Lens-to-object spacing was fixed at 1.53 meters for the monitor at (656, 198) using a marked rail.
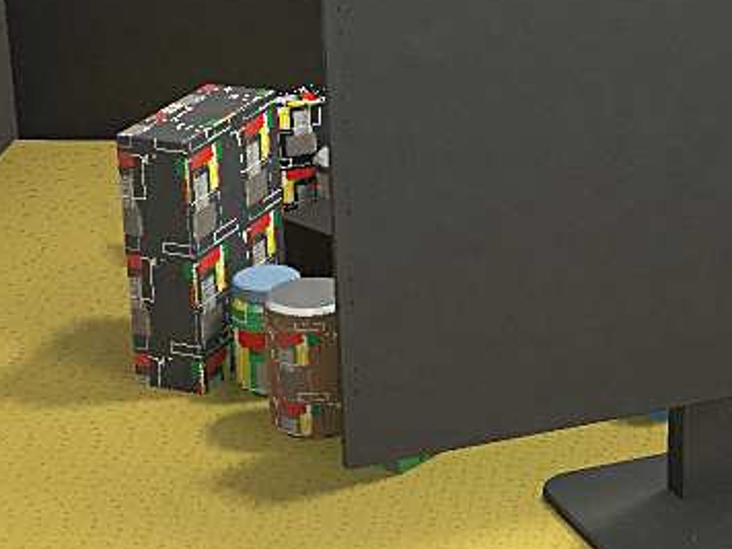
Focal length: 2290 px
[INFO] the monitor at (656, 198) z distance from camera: 1.53 meters
